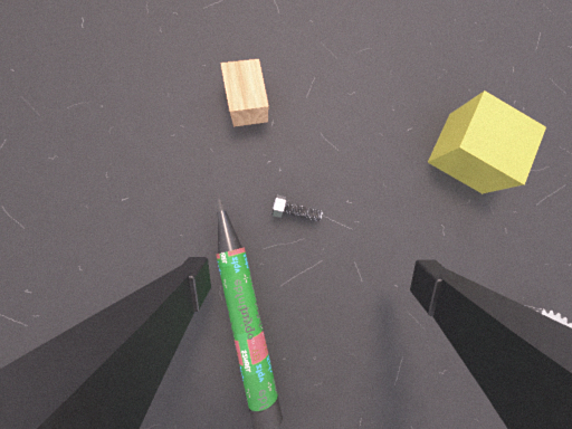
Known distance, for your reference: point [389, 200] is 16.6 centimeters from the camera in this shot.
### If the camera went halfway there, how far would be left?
8.3 centimeters.

